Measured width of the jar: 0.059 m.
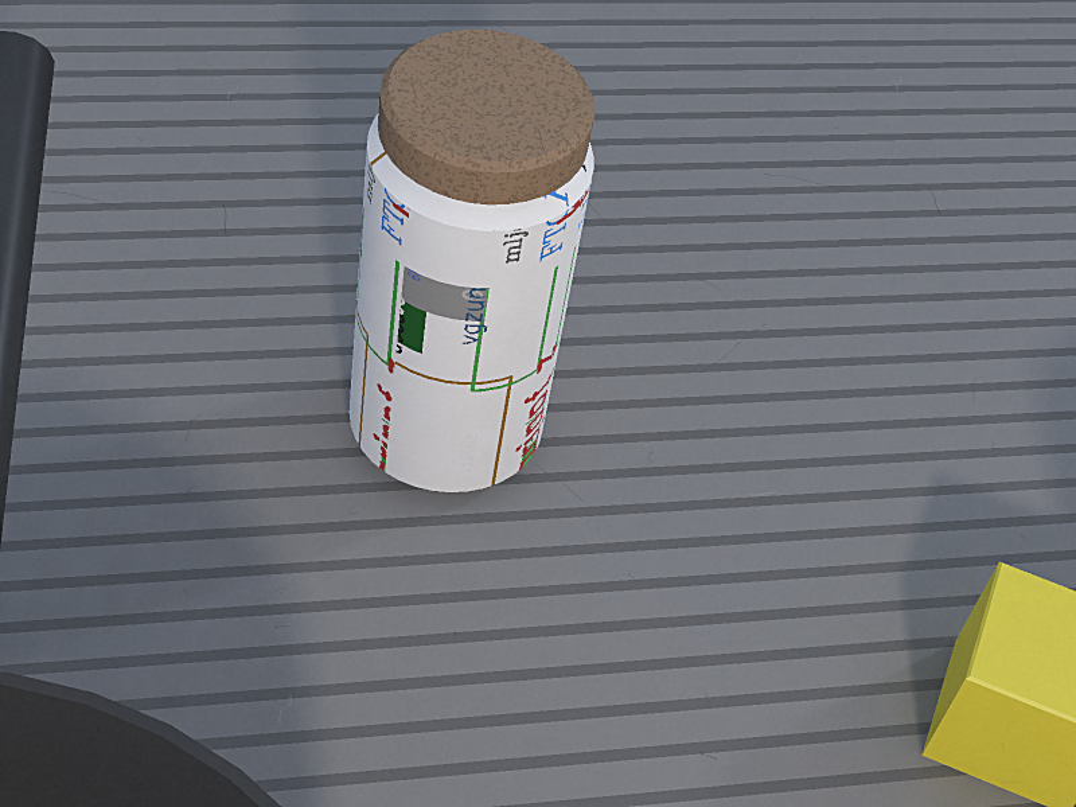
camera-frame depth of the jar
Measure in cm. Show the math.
Real size = 5.9 cm (from the question)
Edges: (359, 253), (573, 268)
Size in pixels = √((573 − 359)² + (268 − 253)²) = 215 px
Focal length ≈ 1800 px
Distance = focal length × real size ÷ size in pixels = 1800 × 5.9 ÷ 215 = 49.4 cm
